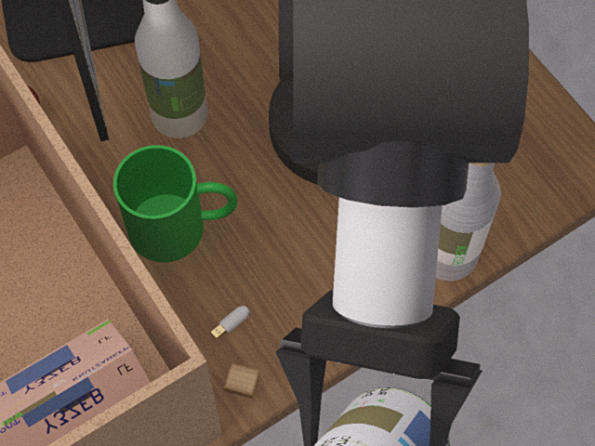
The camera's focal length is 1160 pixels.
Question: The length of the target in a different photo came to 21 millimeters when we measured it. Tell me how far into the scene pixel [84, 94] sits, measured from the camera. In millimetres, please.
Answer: Approx. 1228 millimeters

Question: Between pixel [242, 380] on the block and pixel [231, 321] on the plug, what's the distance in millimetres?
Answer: Approx. 61 millimeters

